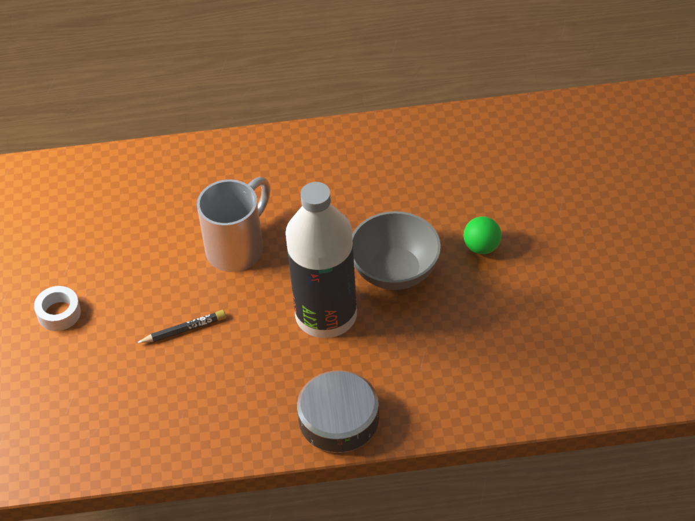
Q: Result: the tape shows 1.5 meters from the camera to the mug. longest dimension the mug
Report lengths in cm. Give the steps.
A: Depth ≈ 150.0 cm, as given
Edges: (232, 179), (239, 271)
Apparent size = √((239 − 232)² + (271 − 179)²) = 92 px
Focal length ≈ 1590 px
Actual size = depth × apparent size ÷ focal length = 150.0 × 92 ÷ 1590 = 8.7 cm
